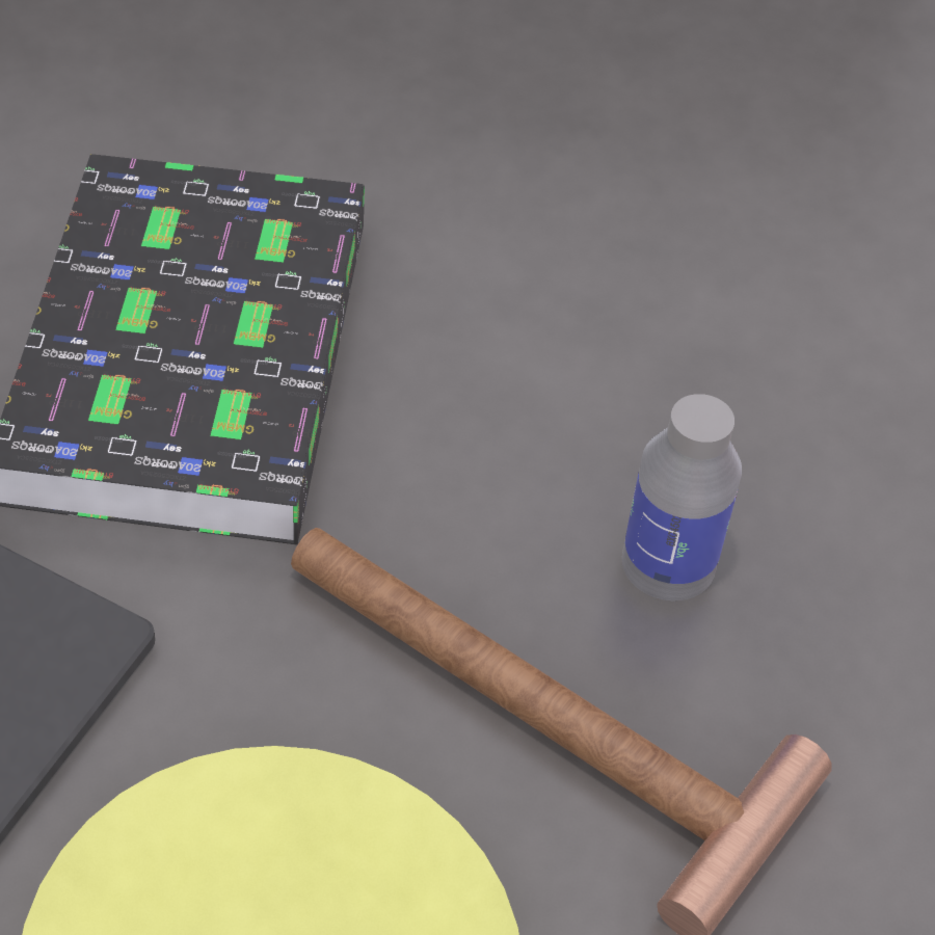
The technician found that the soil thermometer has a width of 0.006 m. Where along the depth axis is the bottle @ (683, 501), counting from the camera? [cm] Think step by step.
Actual span ~ 4.7 cm
Opposite edges: (636, 484), (731, 508)
Span in pixels = sqrt((731 - 636)**2 + (508 - 484)**2) = 98 px
Focal length ~ 1990 px
Distance from the camera = focal length * actual span / span in pixels = 1990 * 4.7 / 98 = 95.4 cm
